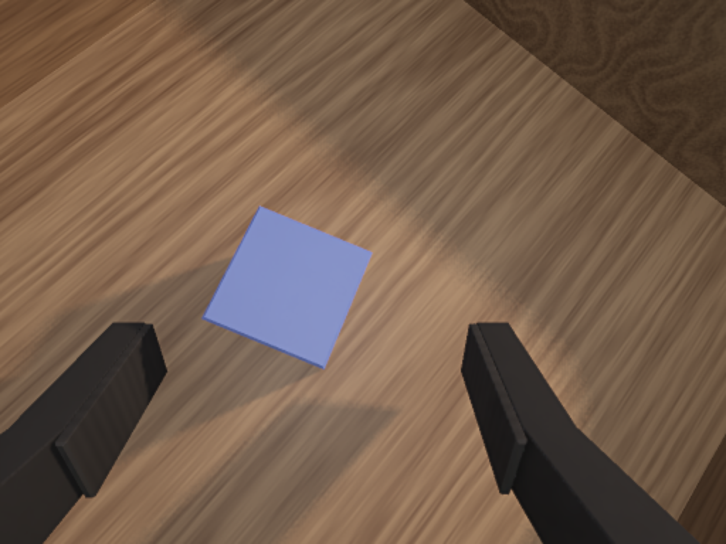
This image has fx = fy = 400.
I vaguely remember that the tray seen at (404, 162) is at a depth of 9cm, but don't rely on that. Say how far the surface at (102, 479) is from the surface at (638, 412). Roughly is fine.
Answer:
13cm
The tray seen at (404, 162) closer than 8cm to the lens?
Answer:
no
